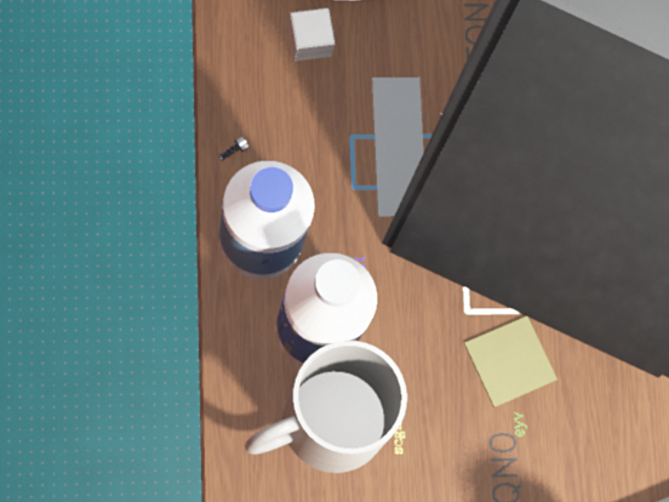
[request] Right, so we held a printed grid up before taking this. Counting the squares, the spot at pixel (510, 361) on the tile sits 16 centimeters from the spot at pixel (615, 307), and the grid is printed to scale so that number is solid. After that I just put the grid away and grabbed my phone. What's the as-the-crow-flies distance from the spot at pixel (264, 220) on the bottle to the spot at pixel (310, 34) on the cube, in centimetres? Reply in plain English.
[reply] It comes to 25 centimeters.
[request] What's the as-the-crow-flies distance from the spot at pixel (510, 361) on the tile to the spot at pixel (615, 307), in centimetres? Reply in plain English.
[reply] 16 centimeters
